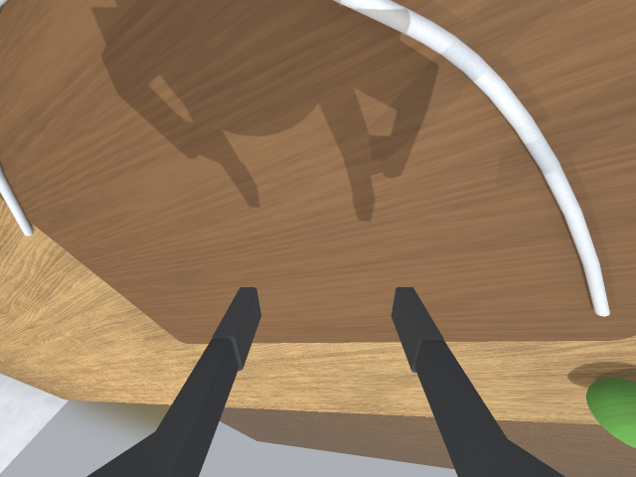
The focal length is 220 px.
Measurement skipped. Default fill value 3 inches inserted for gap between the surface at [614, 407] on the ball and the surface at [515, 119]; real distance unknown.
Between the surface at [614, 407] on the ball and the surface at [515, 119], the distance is 8 inches.
